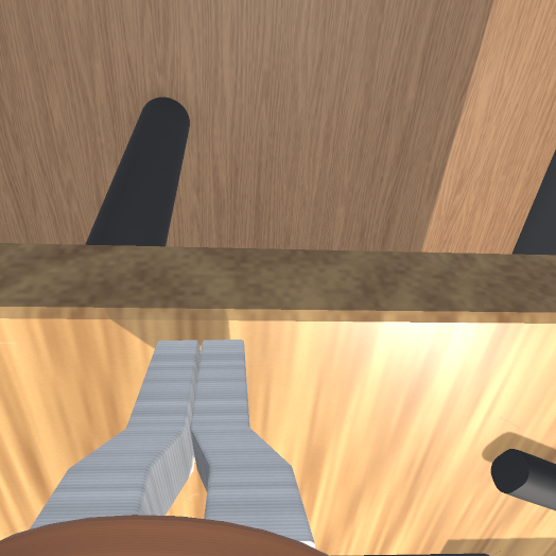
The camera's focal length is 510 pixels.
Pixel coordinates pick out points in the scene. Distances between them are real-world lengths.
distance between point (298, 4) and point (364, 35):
12.4 centimeters.
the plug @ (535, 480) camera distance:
15.6 centimeters.
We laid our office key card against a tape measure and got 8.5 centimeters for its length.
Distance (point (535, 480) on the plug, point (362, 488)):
5.4 centimeters.
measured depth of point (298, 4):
84.1 centimeters.
